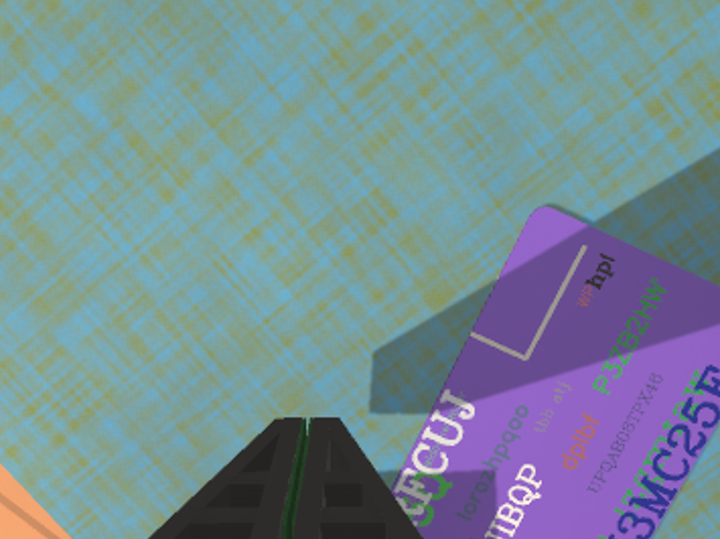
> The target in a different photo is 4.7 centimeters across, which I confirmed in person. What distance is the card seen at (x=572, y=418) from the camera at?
The range from the camera to the card seen at (x=572, y=418) is 12.5 centimeters.
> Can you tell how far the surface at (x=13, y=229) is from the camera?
The camera is separated from the surface at (x=13, y=229) by 12 centimeters.
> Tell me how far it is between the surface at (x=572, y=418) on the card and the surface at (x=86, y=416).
A string stretched from the surface at (x=572, y=418) on the card to the surface at (x=86, y=416) would measure 10.2 centimeters.
